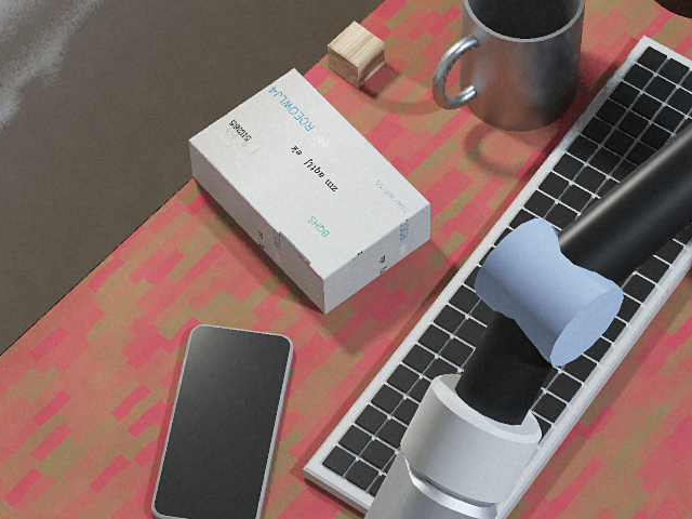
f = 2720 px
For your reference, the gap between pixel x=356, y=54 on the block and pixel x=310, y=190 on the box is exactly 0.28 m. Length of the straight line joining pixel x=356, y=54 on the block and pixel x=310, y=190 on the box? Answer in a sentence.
Pixel x=356, y=54 on the block and pixel x=310, y=190 on the box are 0.28 m apart.
